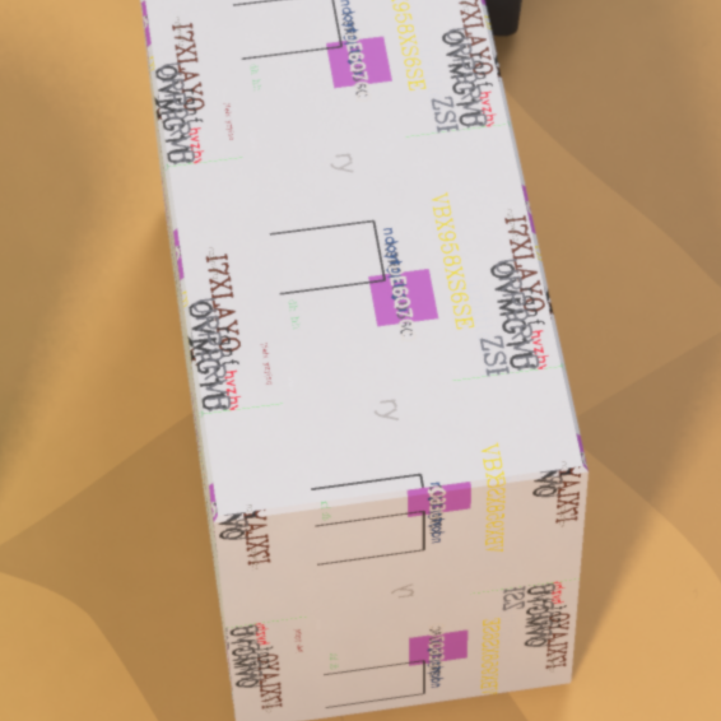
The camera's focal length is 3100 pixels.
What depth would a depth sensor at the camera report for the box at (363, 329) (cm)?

53.2 centimetres

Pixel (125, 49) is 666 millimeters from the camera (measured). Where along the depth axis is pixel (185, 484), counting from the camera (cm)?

60.5 centimetres

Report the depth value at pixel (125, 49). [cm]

66.6 centimetres

